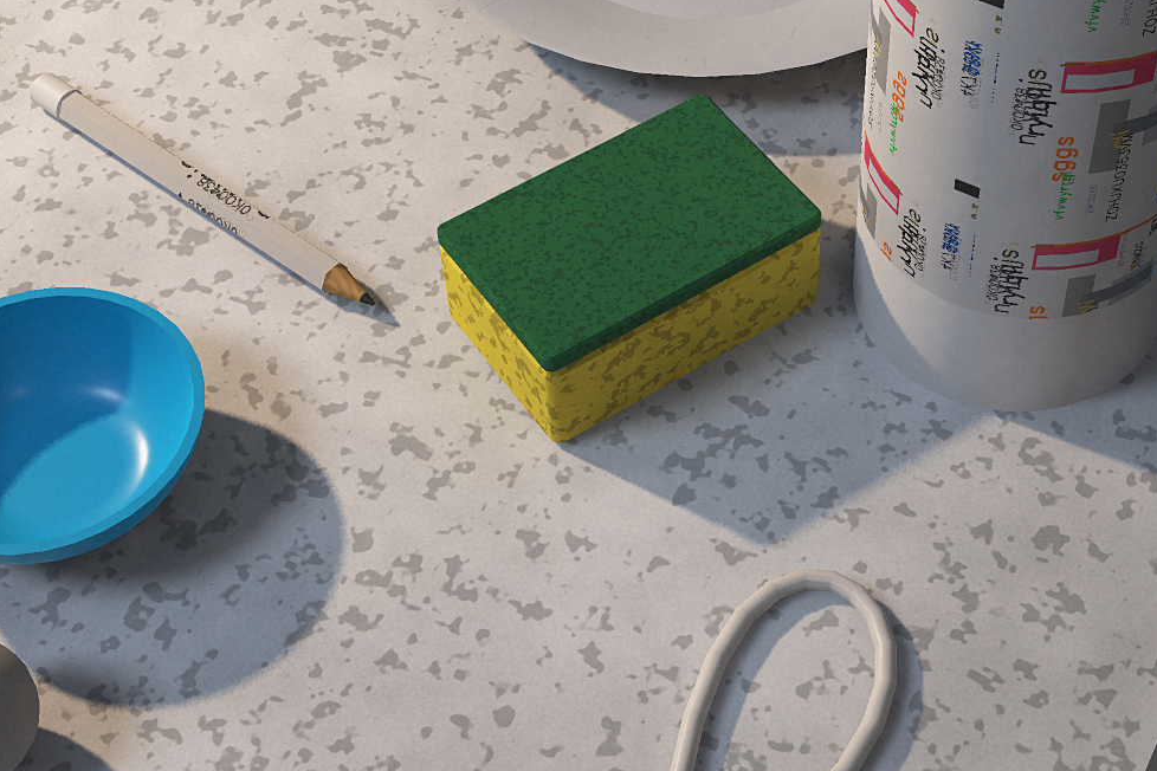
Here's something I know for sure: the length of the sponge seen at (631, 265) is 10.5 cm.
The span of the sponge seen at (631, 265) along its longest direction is 10.5 cm.
